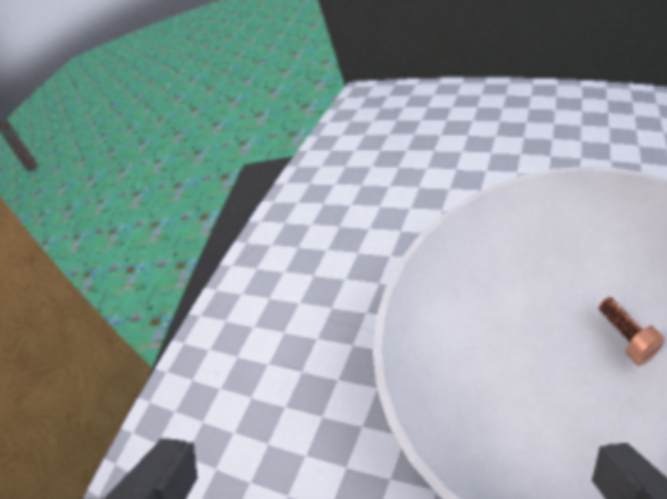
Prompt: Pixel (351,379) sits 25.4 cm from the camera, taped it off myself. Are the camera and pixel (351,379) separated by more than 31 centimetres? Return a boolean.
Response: False

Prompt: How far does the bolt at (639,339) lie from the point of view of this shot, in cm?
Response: The range from the camera to the bolt at (639,339) is 19.3 centimetres.

